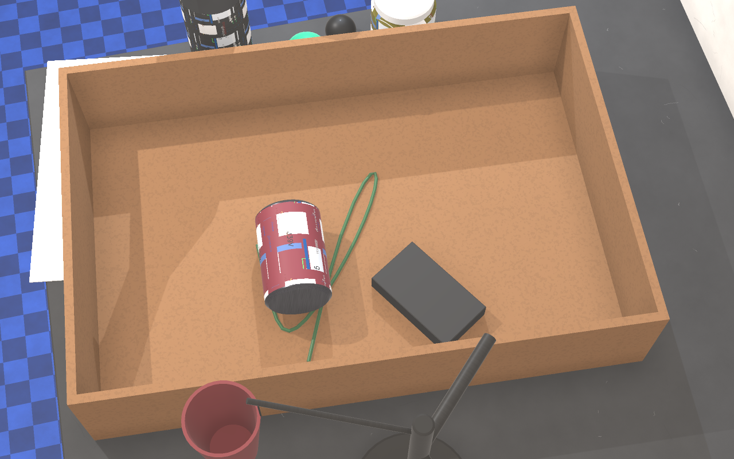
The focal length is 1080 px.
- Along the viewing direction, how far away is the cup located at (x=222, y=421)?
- 0.981 m
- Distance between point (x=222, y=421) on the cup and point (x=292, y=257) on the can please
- 0.237 m
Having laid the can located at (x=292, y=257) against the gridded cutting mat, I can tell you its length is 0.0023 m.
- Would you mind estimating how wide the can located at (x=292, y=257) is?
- 0.072 m
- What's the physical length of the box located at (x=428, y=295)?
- 0.117 m
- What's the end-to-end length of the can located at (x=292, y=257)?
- 0.0023 m can't be right. It looks like about 0.126 m.
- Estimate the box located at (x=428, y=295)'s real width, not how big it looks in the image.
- 0.069 m
